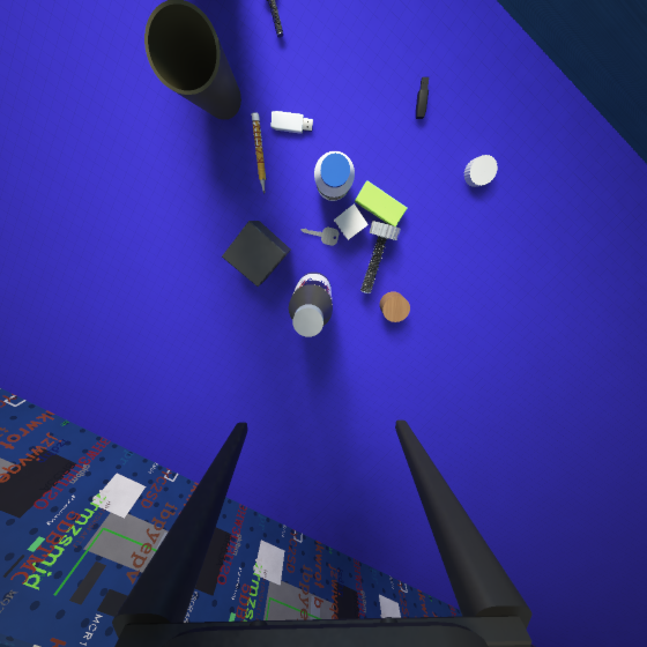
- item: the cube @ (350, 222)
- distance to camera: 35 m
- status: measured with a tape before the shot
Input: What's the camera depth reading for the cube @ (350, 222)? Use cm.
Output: Roughly 35.2 centimetres. The 35 m figure must have the wrong number or unit.
